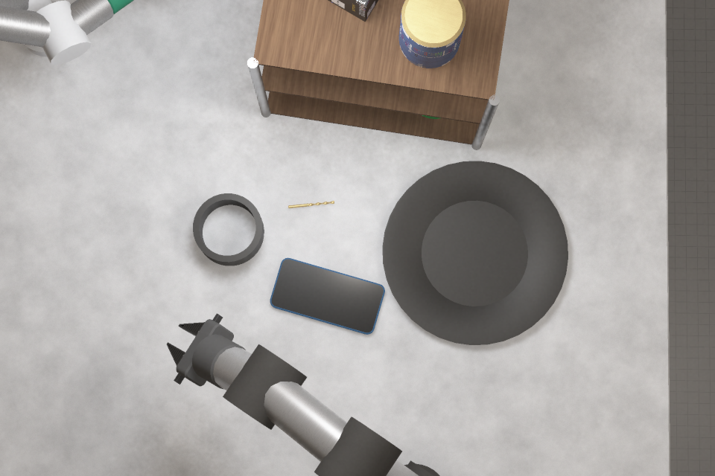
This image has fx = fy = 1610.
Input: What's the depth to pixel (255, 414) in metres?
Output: 1.85 metres
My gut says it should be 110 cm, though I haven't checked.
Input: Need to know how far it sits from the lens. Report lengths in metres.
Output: 1.85 metres
